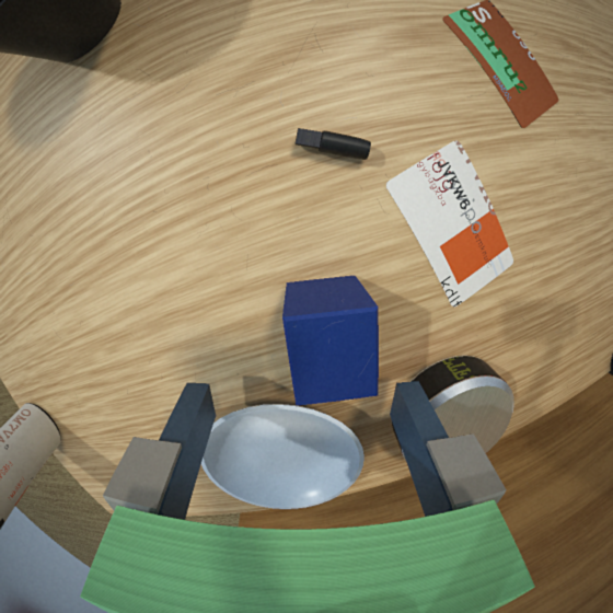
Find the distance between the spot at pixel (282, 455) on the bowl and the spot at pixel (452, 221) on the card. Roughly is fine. 19 centimeters
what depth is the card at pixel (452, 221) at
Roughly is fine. 15 centimeters
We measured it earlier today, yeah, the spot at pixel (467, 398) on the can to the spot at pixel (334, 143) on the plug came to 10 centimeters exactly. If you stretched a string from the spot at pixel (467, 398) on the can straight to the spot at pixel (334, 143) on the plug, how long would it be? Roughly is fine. 10 centimeters
